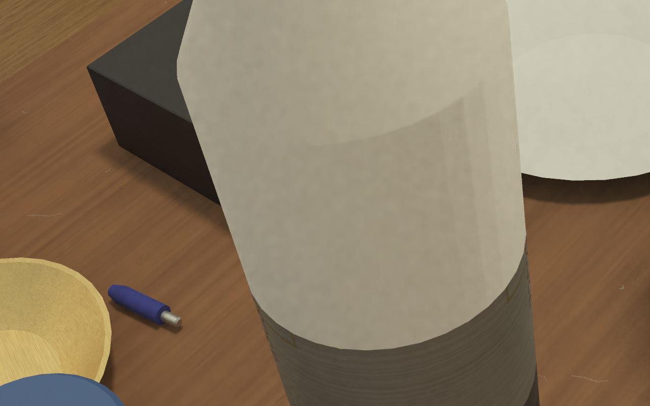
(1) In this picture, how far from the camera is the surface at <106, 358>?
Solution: Approximately 49.7 cm
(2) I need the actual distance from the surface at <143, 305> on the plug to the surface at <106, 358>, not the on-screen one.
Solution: Approximately 4.6 cm
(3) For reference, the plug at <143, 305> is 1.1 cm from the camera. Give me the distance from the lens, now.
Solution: It looks closer to 53.7 cm, so I'd double-check that 1.1 cm.
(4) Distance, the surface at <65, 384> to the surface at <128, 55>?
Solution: Approximately 30.8 cm
